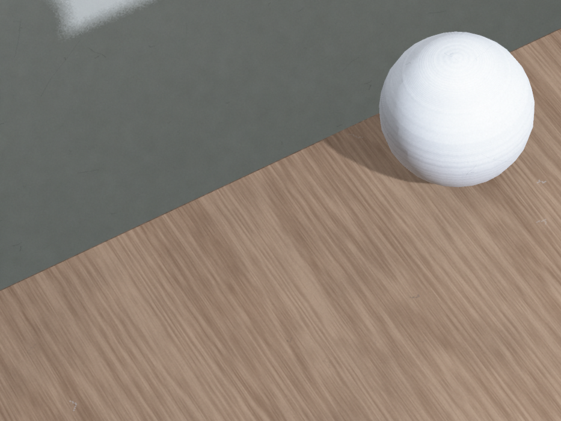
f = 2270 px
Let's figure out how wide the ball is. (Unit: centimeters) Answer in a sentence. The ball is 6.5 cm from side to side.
The span of the ball from edge to edge is 6.5 cm.
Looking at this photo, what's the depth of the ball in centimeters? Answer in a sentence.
The depth of the ball is 93.8 cm.
